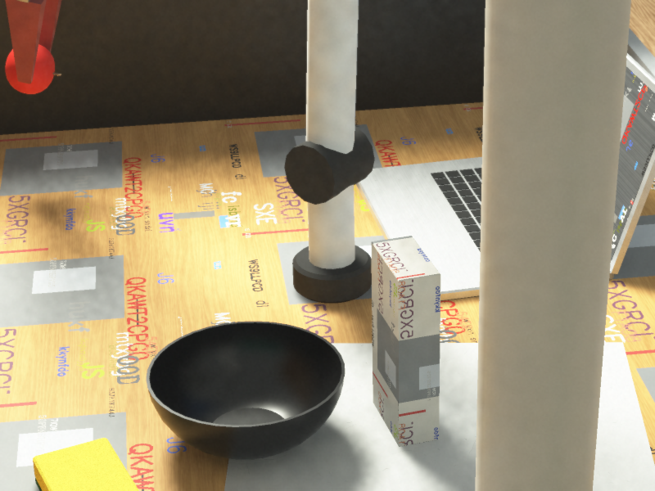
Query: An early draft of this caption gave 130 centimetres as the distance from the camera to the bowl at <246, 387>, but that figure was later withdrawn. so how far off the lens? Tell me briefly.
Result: 156.8 centimetres, roughly.
